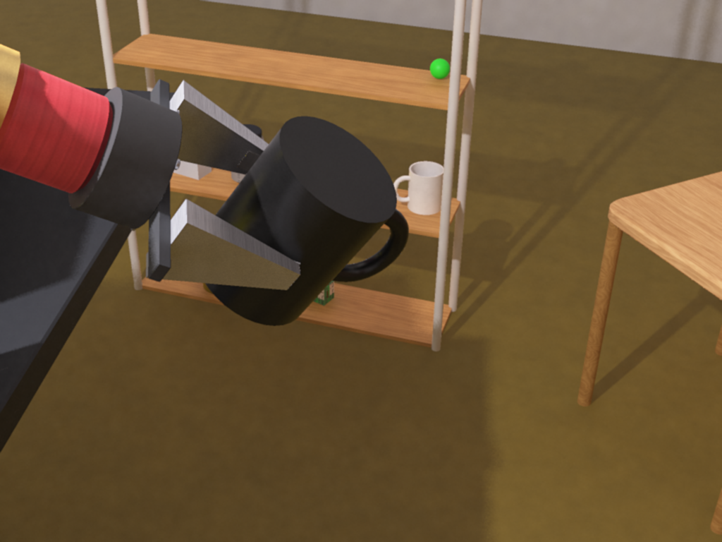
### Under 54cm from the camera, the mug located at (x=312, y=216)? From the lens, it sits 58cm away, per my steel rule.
no

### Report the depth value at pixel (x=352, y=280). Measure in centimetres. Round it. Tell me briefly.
In camera coordinates, pixel (x=352, y=280) has a depth of 70cm.

